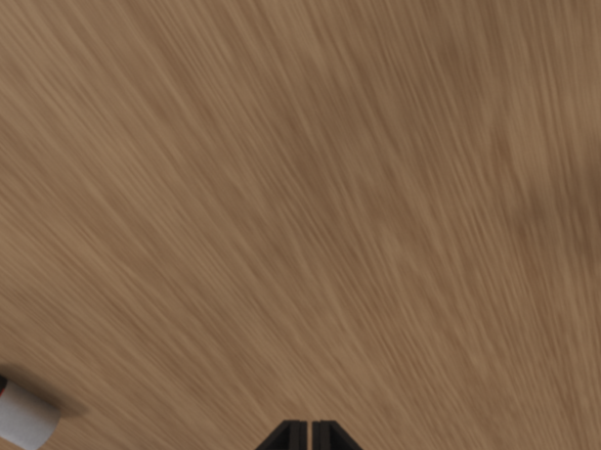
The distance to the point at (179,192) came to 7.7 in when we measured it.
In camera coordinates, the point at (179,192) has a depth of 7.7 in.
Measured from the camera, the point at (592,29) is 5.9 in away.
